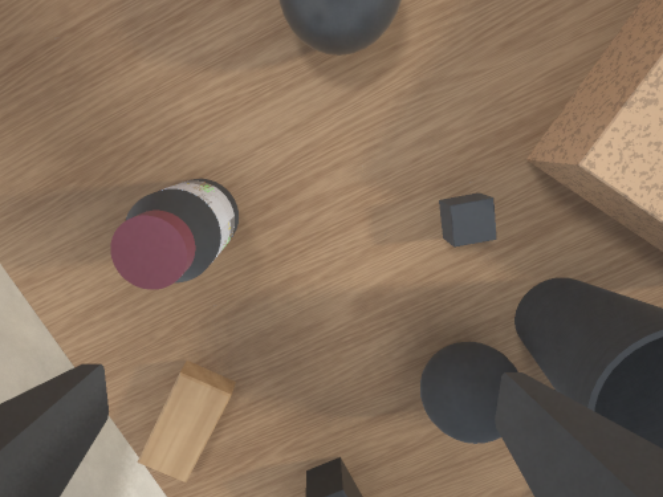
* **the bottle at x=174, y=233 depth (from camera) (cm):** 17.2
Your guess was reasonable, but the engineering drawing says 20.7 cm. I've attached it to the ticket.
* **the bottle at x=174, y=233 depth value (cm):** 20.7
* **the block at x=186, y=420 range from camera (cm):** 32.8
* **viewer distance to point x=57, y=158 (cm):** 30.1
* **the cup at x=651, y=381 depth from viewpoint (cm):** 28.6
